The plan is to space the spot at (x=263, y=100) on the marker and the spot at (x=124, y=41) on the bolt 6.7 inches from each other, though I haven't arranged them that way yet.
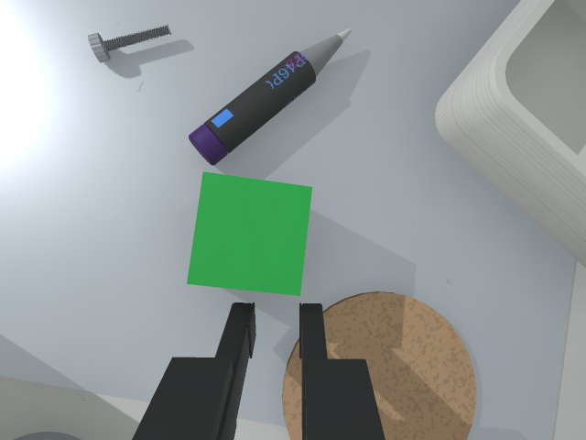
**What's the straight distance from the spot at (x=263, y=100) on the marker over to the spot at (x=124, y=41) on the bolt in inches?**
about 2.8 inches

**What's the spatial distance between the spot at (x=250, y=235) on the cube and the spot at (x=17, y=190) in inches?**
about 4.5 inches

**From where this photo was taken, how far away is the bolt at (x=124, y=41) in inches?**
about 6.6 inches

